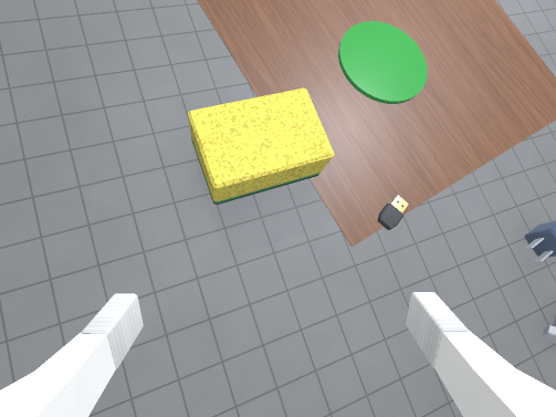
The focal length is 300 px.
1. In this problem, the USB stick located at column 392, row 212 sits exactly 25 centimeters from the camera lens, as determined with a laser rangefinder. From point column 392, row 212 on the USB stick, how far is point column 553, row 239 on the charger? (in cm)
approximately 14 centimeters
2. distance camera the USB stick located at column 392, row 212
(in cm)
25 centimeters
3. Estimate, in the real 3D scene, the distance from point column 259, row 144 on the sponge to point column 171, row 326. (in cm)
approximately 13.9 centimeters
